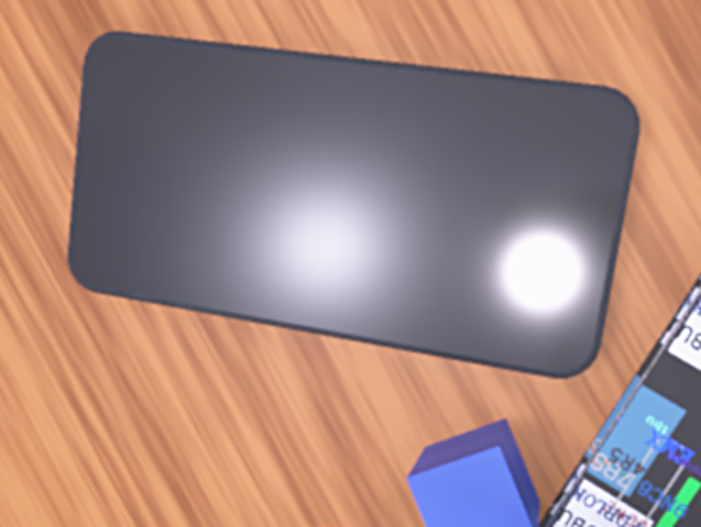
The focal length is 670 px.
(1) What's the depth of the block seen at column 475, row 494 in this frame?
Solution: The block seen at column 475, row 494 sits about 146 millimeters away.
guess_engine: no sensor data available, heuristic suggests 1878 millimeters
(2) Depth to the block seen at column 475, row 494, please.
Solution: The camera is 146 millimeters from the block seen at column 475, row 494.
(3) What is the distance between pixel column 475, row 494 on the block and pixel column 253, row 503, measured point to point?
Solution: I get 70 millimeters.
